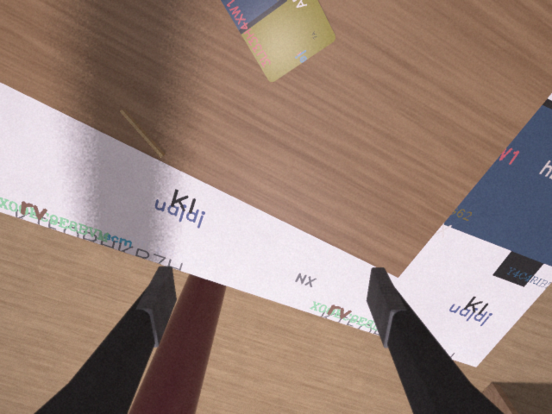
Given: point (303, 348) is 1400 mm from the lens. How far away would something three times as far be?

That would be 4200 mm.

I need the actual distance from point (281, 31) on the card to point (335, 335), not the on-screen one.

I get 1303 mm.

